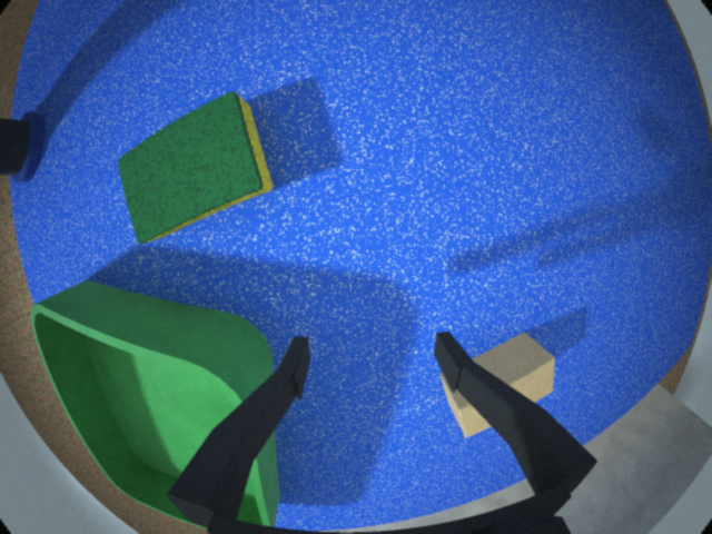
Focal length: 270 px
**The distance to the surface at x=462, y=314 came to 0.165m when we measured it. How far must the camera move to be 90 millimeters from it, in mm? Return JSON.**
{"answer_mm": 75}

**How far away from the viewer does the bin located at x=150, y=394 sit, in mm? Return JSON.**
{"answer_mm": 169}

